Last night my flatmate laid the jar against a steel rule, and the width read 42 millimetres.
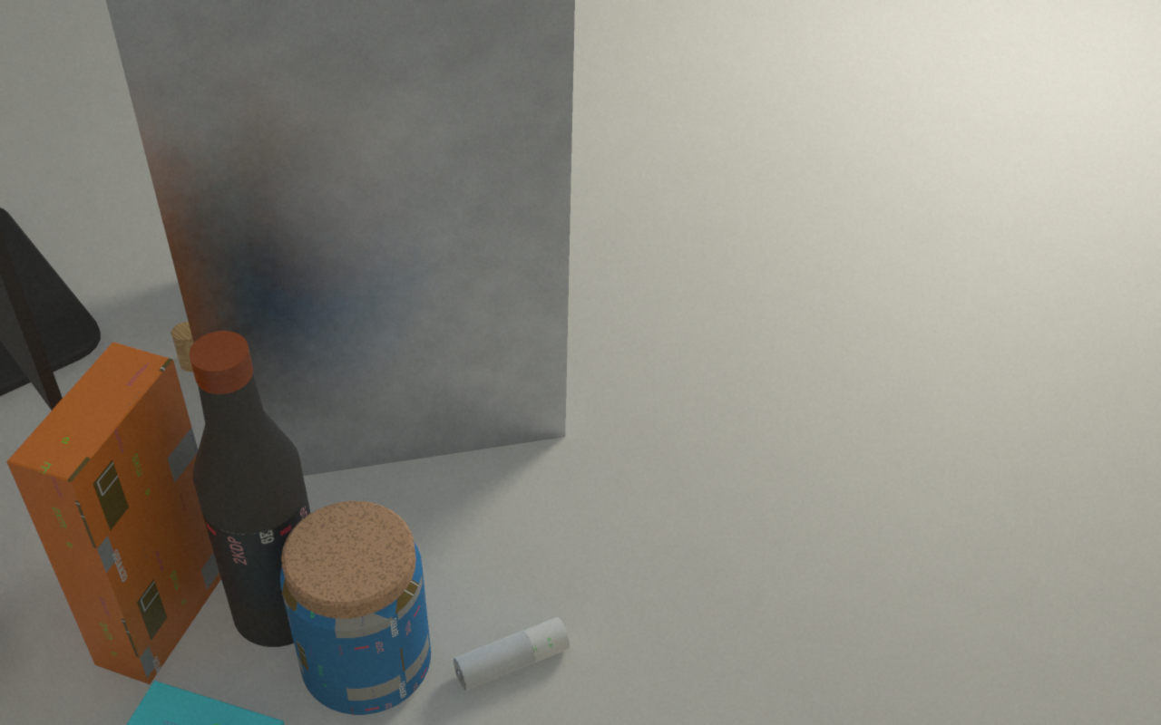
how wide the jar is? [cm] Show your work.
Real size ≈ 4.2 cm (your figure)
No estimate is needed, so the answer is 4.2 cm.
